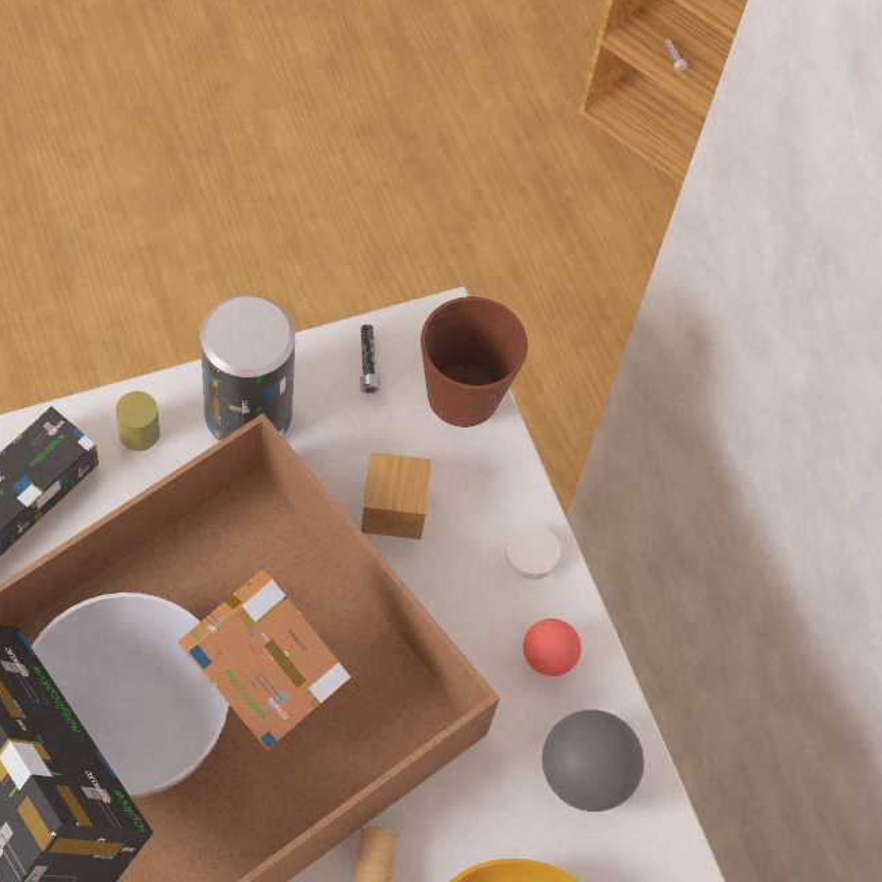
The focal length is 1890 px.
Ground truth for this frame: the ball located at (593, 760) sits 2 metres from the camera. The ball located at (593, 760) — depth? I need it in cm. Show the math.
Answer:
Depth: about 200.0 cm (as stated)
No estimate is needed, so the answer is 200.0 cm.
